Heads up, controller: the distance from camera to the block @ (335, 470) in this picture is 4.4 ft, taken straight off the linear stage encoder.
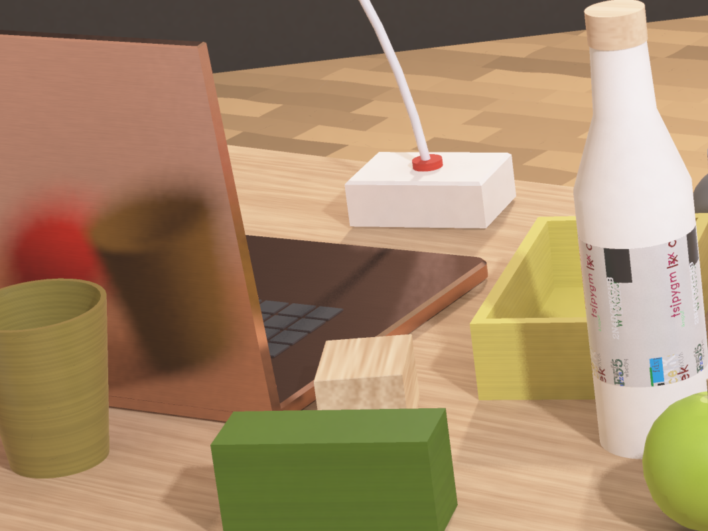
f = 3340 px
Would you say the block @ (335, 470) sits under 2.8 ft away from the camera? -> No
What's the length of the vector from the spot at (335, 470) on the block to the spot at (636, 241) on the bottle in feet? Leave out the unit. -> 0.5
